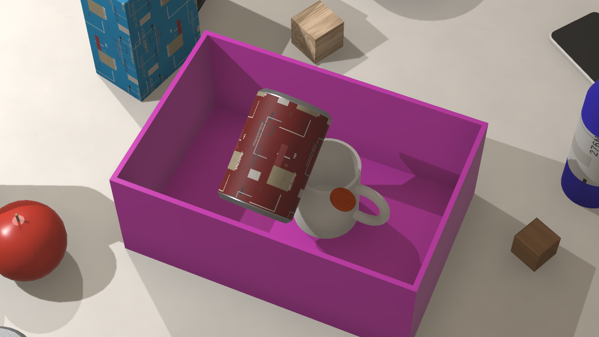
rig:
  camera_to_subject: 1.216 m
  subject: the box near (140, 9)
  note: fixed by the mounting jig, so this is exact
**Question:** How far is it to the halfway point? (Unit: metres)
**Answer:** It works out to 0.608 m.

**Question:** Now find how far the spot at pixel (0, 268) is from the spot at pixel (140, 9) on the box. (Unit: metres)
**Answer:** It comes to 0.291 m.

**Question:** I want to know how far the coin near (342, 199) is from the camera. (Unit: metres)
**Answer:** 1.136 m from the camera.

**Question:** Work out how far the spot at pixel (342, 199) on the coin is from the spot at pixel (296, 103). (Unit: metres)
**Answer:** 0.108 m

